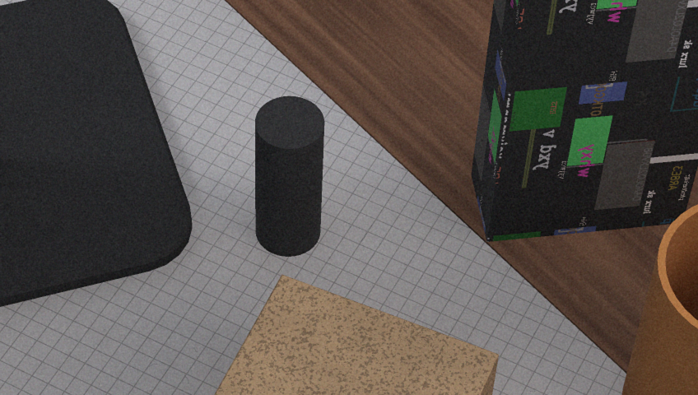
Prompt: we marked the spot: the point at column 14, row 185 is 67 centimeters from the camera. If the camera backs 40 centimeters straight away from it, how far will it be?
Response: 107 centimeters

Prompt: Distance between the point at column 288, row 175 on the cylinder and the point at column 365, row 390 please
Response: 8 centimeters

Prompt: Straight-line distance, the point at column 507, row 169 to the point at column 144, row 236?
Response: 12.1 centimeters

